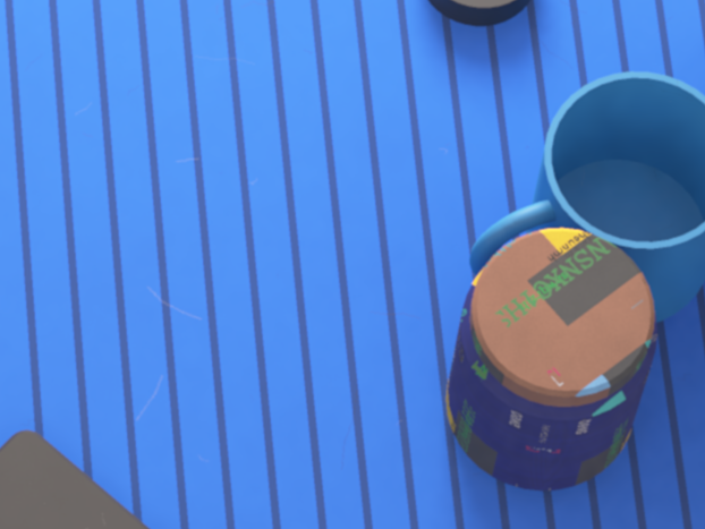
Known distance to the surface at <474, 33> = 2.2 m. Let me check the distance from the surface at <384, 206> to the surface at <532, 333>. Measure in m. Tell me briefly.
0.2 m
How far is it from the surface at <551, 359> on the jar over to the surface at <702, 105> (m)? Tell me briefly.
0.2 m
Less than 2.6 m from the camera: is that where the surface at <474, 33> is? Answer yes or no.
yes
